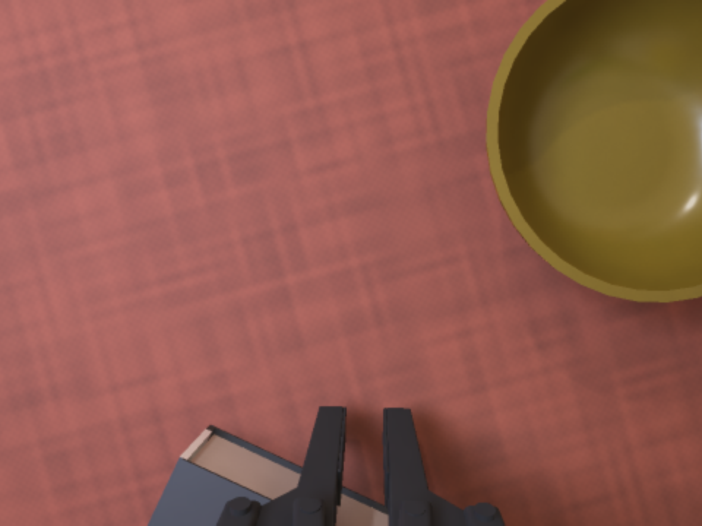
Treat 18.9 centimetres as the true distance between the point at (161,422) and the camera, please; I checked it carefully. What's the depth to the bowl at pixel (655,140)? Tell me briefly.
The camera is 18.2 centimetres from the bowl at pixel (655,140).

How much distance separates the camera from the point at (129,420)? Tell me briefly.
That's 18.9 centimetres.

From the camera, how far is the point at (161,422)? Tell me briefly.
From what you told me, 18.9 centimetres.

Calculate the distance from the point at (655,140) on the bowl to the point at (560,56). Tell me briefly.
Straight line: 4 centimetres.

